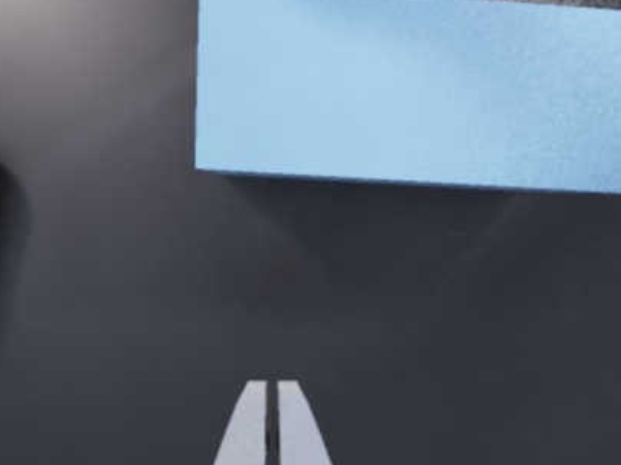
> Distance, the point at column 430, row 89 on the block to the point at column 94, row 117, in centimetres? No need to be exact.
15
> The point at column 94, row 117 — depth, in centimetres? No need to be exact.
19
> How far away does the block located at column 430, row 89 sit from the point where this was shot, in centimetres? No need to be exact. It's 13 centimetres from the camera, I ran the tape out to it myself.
13
